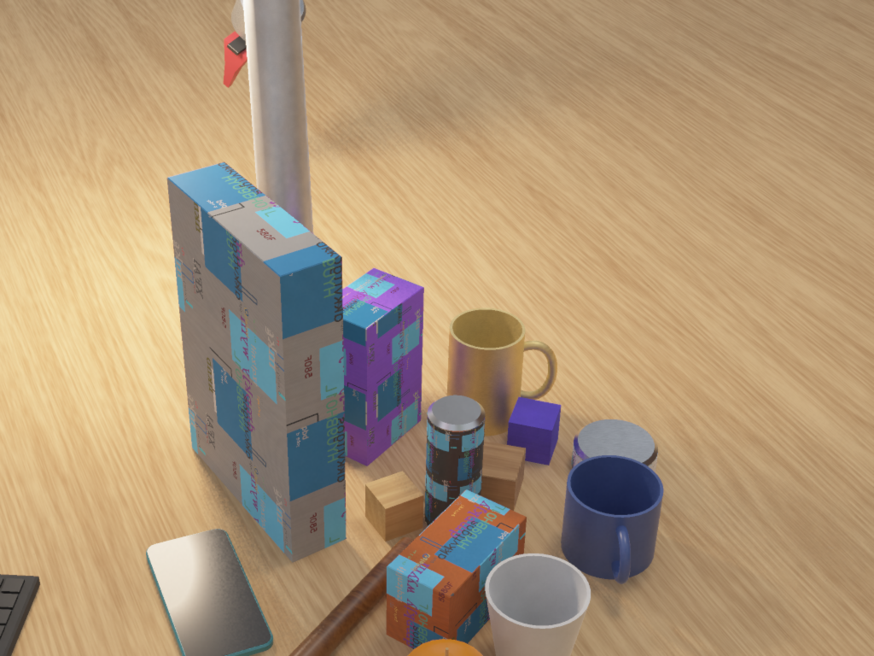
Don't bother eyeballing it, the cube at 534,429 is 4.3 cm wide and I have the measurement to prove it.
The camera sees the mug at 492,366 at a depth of 117.6 cm.
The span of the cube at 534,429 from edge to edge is 4.3 cm.
